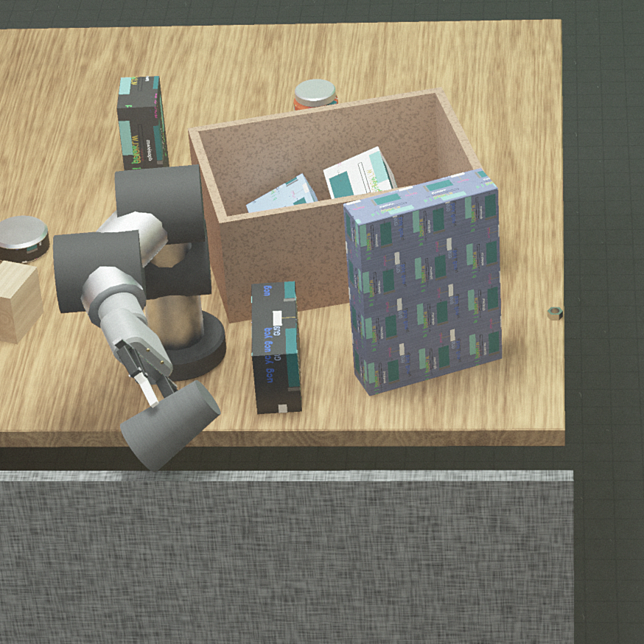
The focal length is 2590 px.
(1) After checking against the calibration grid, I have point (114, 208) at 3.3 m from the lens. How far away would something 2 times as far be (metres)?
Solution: 6.6 m
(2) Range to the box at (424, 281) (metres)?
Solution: around 2.89 m
